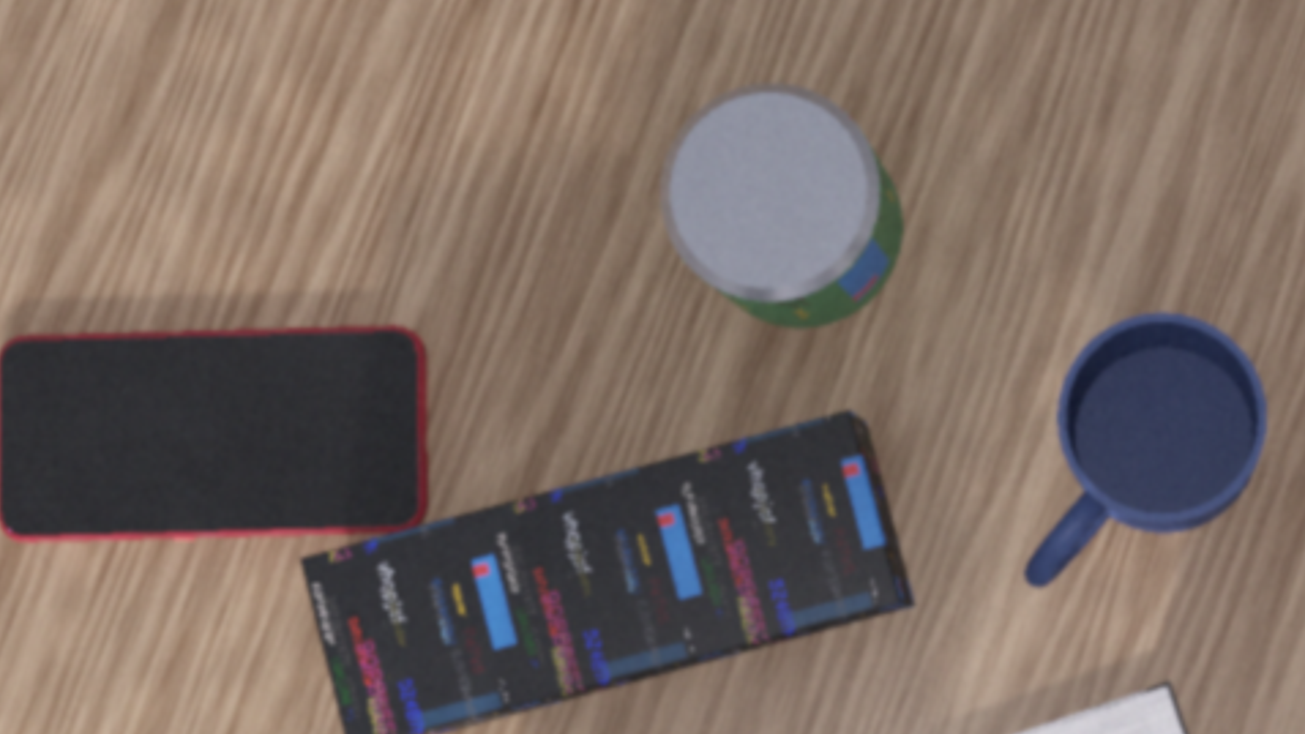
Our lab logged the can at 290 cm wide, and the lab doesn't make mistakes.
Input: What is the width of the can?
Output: 290 cm can't be right. It looks like about 7 cm.
